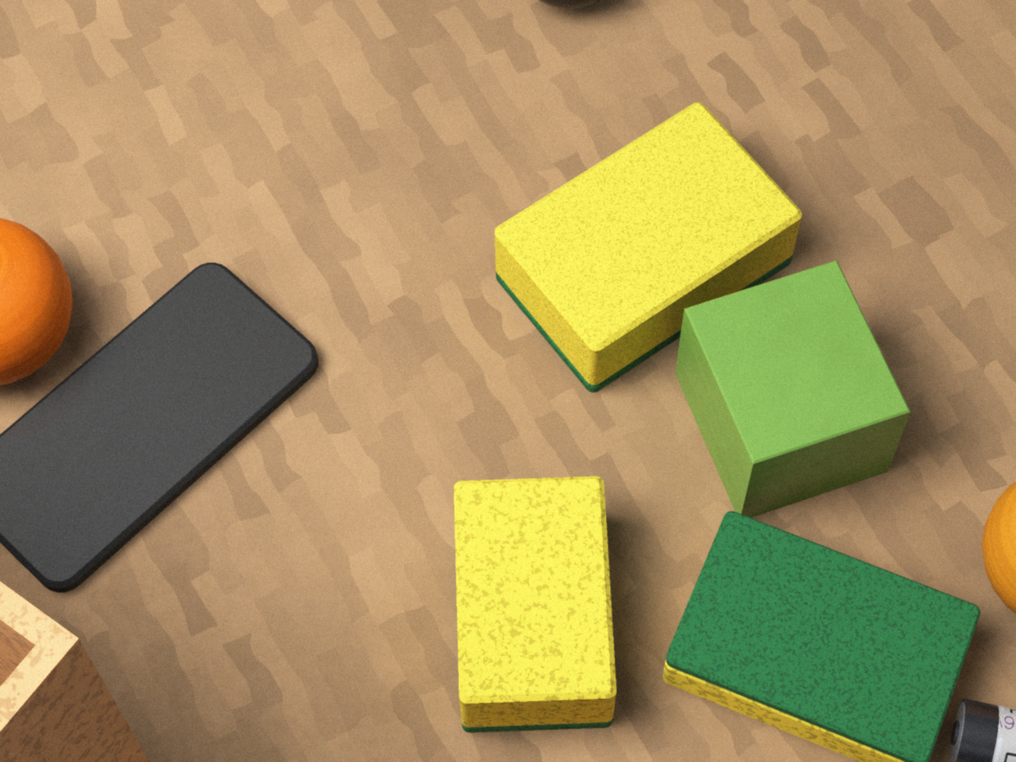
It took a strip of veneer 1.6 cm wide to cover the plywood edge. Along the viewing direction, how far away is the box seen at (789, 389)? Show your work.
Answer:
True size ~ 8.0 cm
Endpoints: (698, 428), (879, 349)
Size in the image = sqrt((879 - 698)**2 + (428 - 349)**2) = 197 px
Focal length ~ 2100 px
Distance = focal length * true size / size in the image = 2100 * 8.0 / 197 = 85.3 cm
